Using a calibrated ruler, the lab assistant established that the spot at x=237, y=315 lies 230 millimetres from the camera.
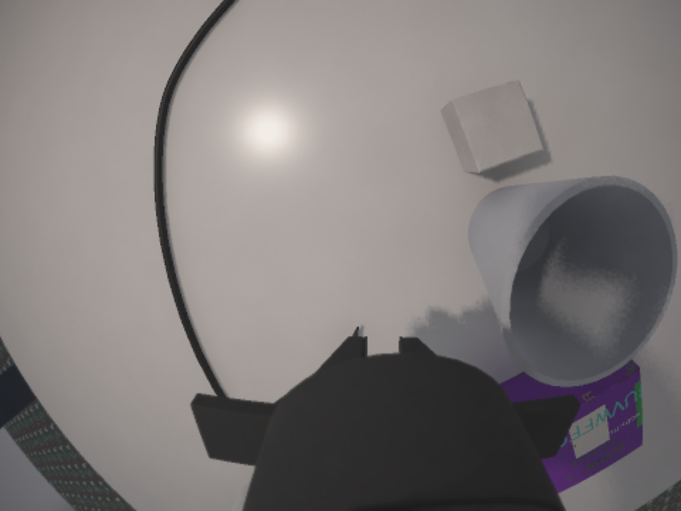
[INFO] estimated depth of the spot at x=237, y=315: 230 millimetres
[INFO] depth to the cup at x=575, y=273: 151 millimetres
